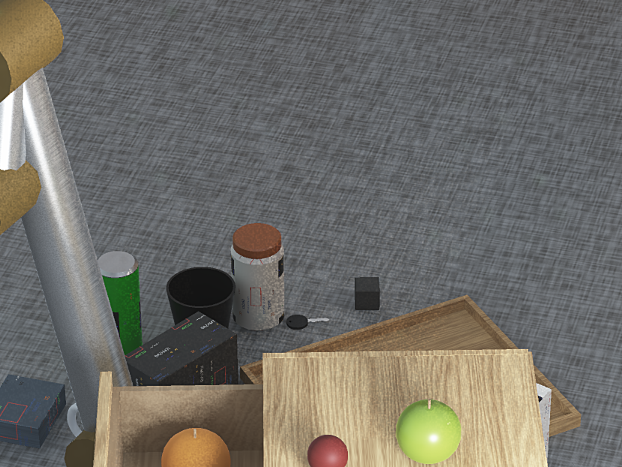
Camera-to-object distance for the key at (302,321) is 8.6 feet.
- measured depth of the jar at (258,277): 8.4 feet
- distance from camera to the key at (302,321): 8.6 feet
